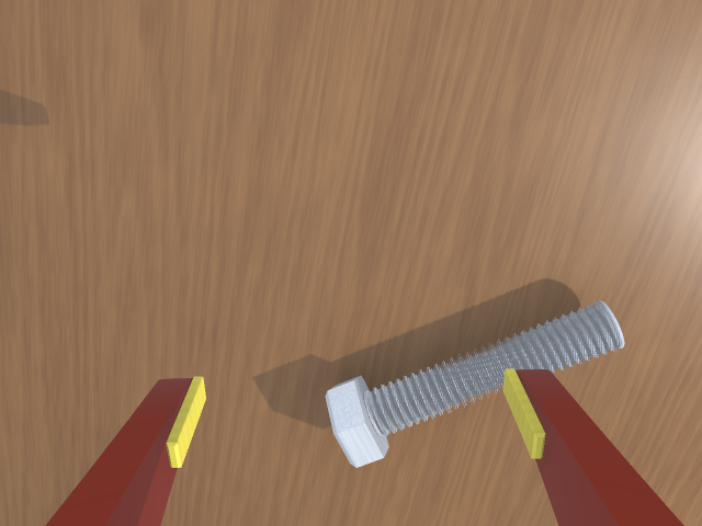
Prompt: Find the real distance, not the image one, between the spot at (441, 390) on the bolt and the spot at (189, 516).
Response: 0.139 meters.

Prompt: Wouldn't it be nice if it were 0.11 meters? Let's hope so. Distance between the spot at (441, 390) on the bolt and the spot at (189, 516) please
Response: 0.139 meters.

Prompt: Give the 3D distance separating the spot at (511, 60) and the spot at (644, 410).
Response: 0.164 meters.

